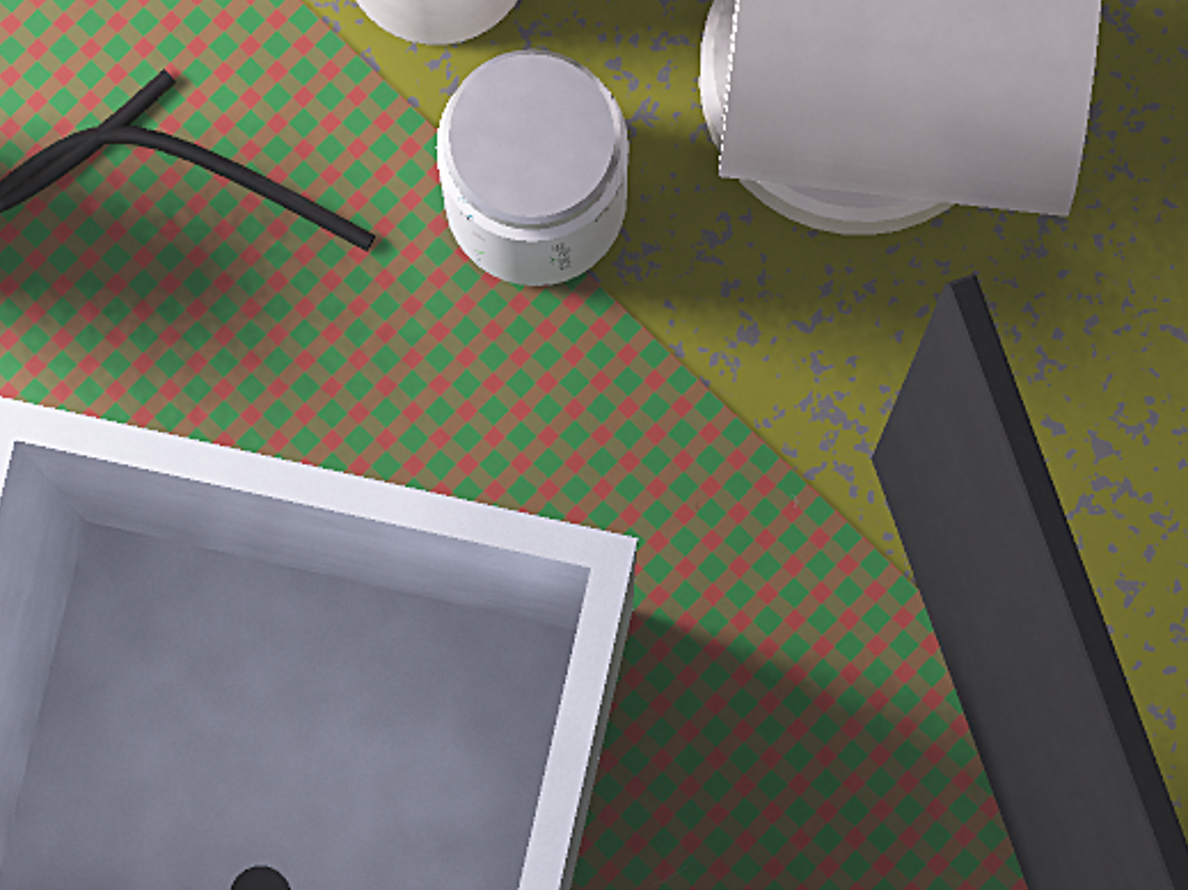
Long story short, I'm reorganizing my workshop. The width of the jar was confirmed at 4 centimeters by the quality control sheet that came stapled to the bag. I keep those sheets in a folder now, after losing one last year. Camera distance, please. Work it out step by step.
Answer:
Actual size: about 4.0 cm (as stated)
Edges: (440, 168), (626, 168)
Size in pixels = 626 - 440 = 186 px
Focal length: about 5040 px
Distance = focal length * actual size / size in pixels = 5040 * 4.0 / 186 = 108.4 cm
